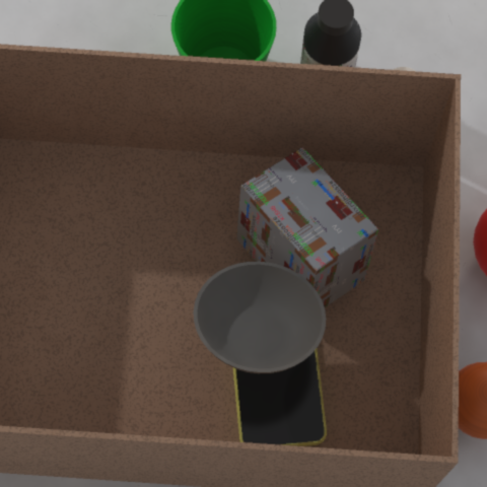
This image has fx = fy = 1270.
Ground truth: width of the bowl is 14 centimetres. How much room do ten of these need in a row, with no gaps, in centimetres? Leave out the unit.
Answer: 140
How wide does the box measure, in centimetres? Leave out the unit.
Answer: 11.6
